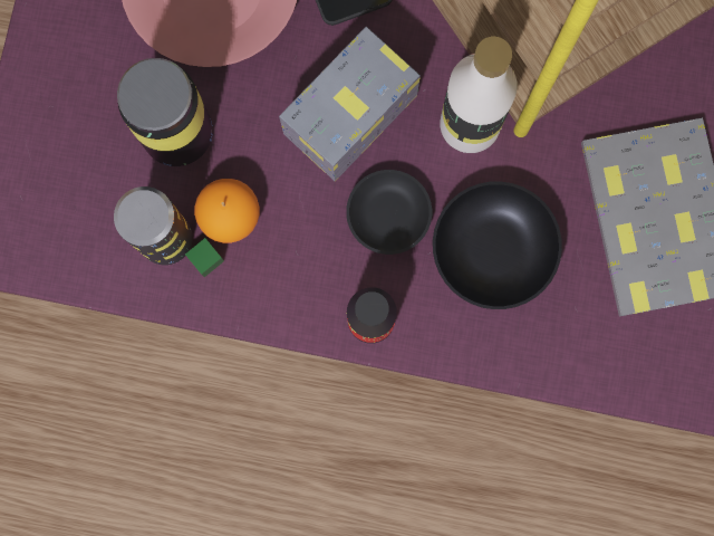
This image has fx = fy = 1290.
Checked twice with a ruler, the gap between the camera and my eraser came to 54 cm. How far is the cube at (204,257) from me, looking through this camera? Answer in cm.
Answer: 124 cm
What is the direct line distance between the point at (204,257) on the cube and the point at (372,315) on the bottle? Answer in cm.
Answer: 19 cm
